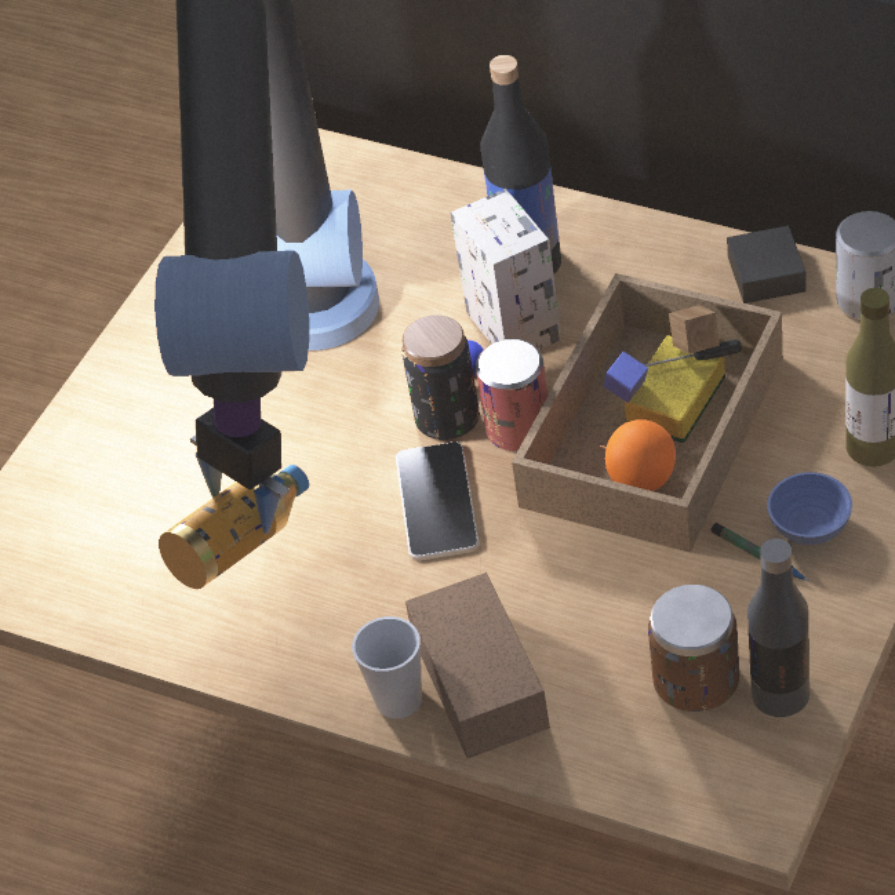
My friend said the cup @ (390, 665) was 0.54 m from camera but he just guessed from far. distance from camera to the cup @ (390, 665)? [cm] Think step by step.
Physical size ~ 10.4 cm
Edge pixels: (385, 617), (389, 717)
Size in the image = sqrt((389 - 385)**2 + (717 - 617)**2) = 100 px
Focal length ~ 2550 px
Distance from the camera = focal length * physical size / size in the image = 2550 * 10.4 / 100 = 265.2 cm
